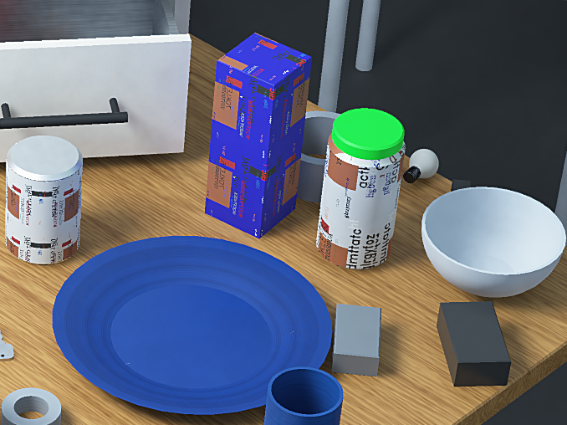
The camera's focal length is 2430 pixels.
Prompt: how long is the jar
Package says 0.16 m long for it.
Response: From what you told me, 0.16 m.

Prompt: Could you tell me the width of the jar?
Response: 0.07 m

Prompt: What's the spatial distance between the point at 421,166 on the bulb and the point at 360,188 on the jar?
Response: It comes to 0.19 m.

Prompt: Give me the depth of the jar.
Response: The camera is 2.33 m from the jar.

